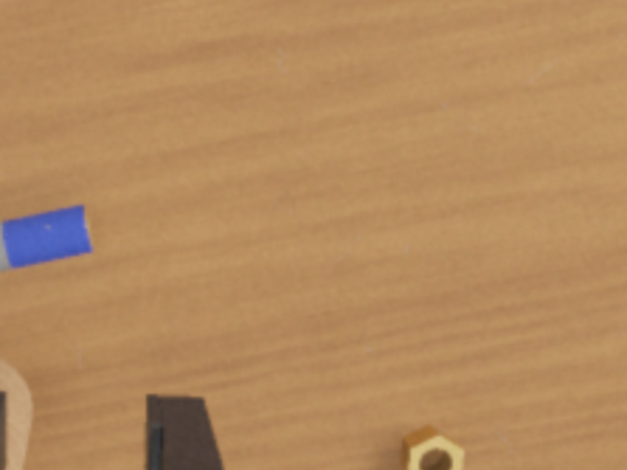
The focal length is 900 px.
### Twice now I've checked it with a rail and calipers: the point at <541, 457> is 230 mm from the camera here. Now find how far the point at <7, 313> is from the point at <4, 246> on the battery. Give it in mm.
about 21 mm

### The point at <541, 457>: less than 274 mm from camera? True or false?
true

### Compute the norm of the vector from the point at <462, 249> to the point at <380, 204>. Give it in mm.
about 21 mm

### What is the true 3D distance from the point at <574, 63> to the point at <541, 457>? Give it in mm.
about 91 mm

